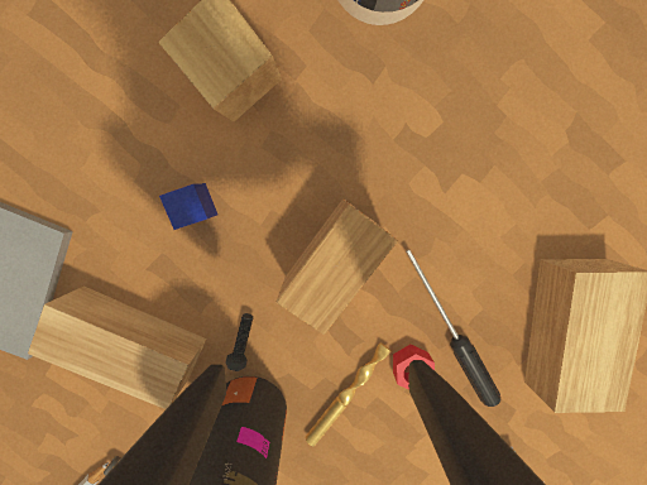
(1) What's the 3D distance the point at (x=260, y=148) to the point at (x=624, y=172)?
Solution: 9.2 inches
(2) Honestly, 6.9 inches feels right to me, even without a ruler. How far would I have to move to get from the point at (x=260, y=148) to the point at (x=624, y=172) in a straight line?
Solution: 9.2 inches
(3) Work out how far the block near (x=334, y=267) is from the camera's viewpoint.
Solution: 6.5 inches
